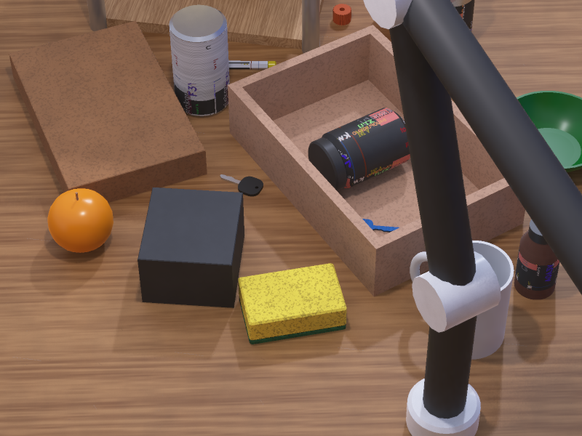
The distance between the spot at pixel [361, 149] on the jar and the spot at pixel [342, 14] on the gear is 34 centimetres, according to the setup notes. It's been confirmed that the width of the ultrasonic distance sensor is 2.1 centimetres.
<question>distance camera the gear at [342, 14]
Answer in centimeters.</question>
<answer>226 centimetres.</answer>
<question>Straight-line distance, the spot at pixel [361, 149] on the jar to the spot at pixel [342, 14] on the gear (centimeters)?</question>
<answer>34 centimetres.</answer>
